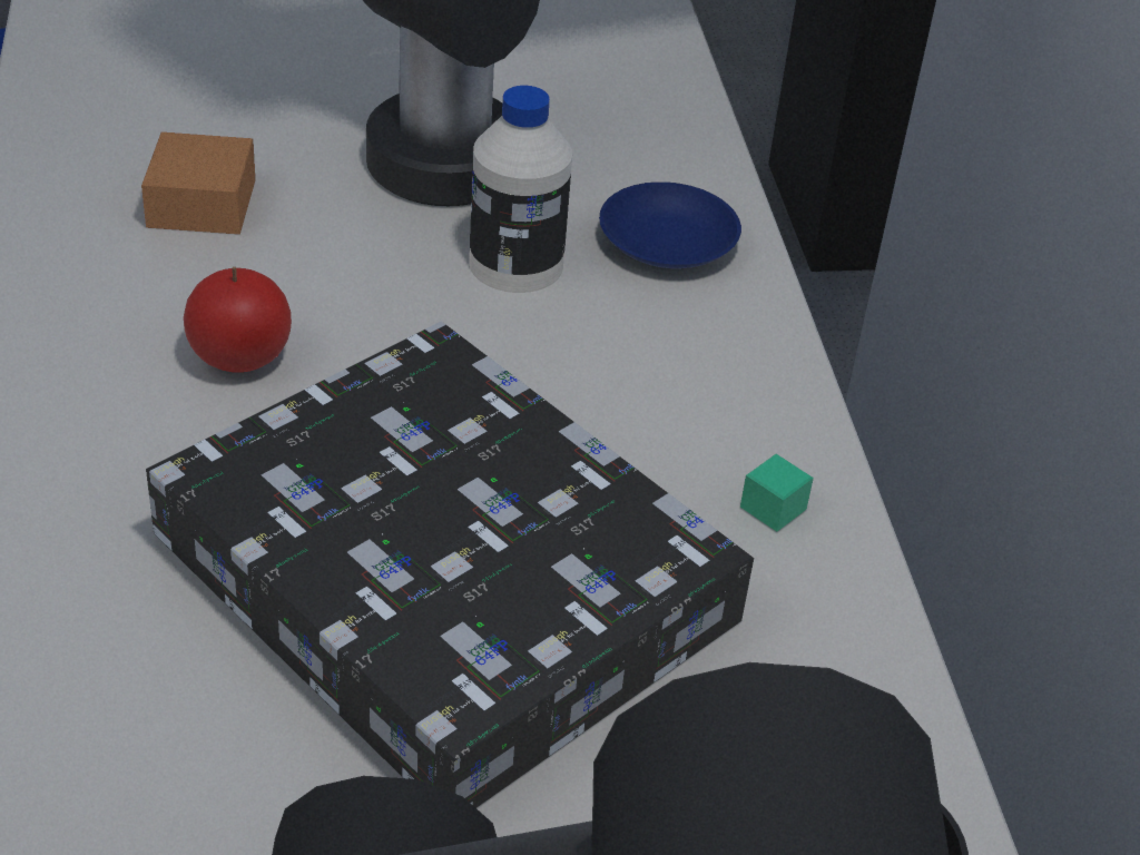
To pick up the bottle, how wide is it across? Approx. 63 mm.
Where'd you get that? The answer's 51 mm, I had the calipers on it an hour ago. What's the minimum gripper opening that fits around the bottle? 51 mm.
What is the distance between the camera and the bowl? Approx. 1020 mm.
